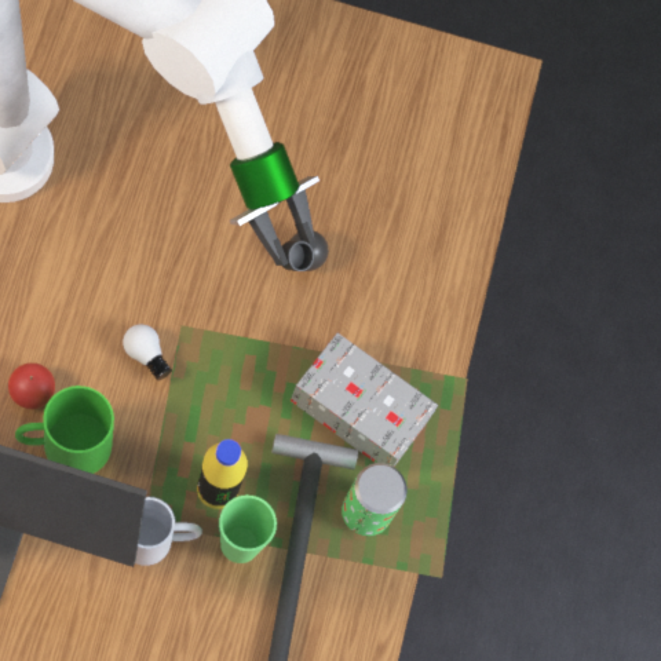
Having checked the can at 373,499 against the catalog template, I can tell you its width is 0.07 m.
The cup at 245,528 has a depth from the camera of 2.7 m.
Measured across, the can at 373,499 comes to 0.07 m.
